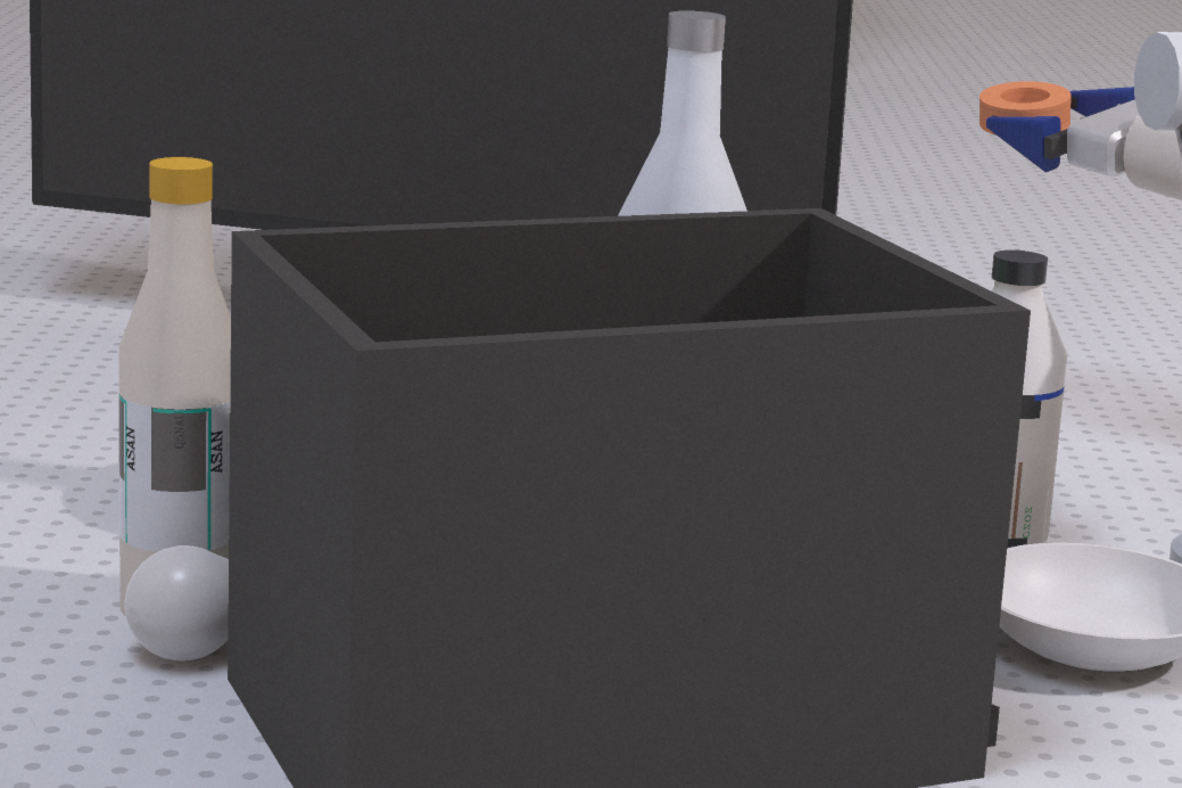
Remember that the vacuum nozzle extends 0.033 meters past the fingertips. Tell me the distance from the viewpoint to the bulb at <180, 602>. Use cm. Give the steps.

Actual size ≈ 4.9 cm
Endpoints: (125, 602), (228, 602)
Apparent size = 228 - 125 = 103 px
Focal length ≈ 2430 px
Depth = focal length × actual size / apparent size = 2430 × 4.9 / 103 = 115.6 cm
